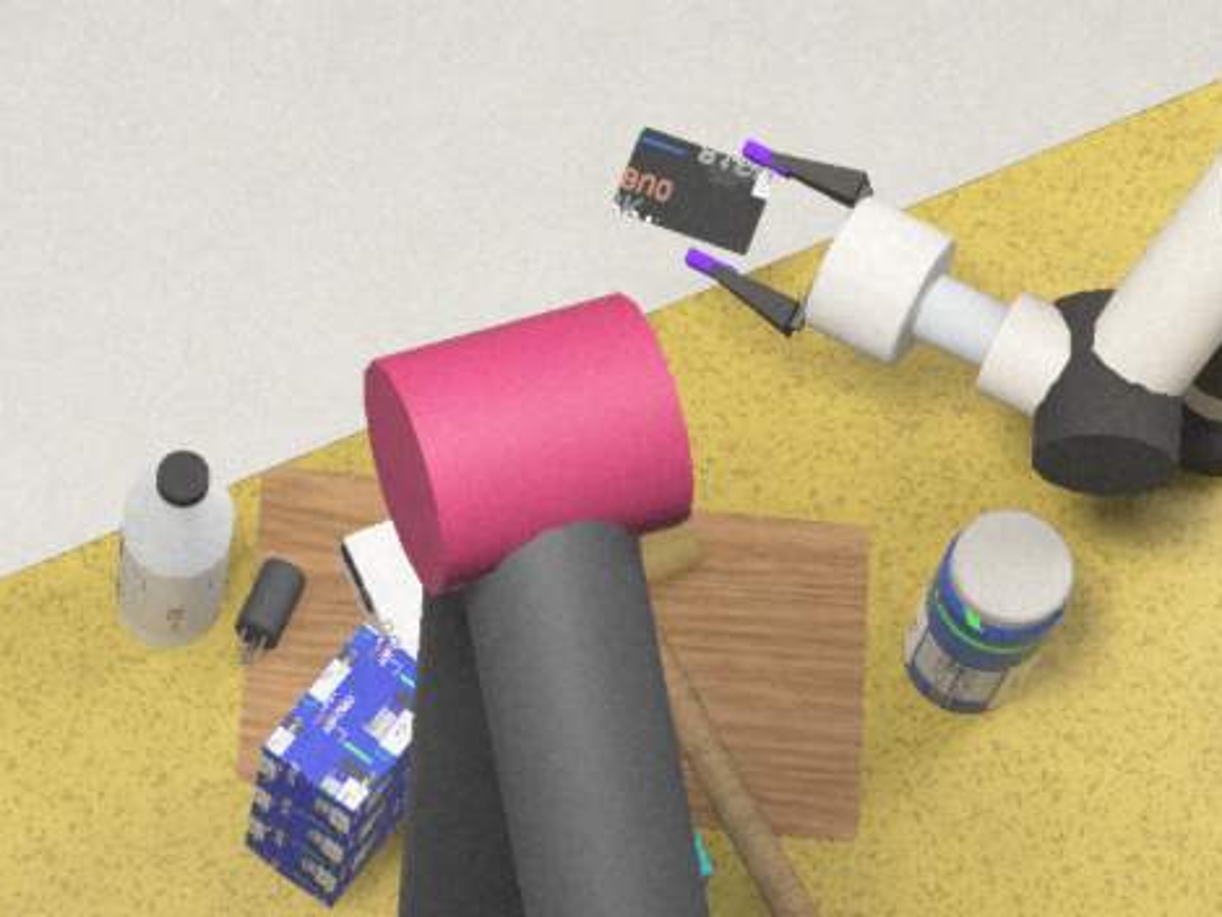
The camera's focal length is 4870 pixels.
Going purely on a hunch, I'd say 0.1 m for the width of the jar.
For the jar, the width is 0.08 m.
